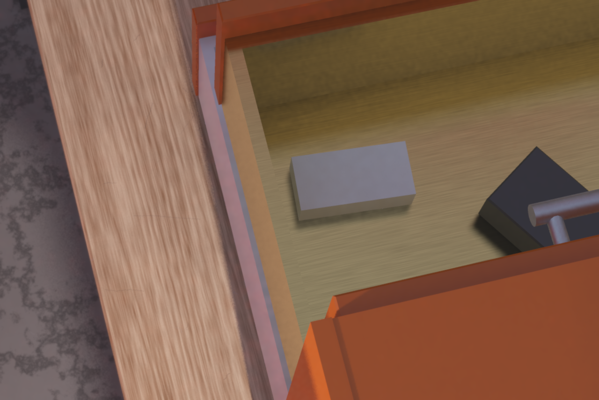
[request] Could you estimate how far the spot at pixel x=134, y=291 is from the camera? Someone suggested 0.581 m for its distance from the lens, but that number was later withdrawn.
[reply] 1.033 m
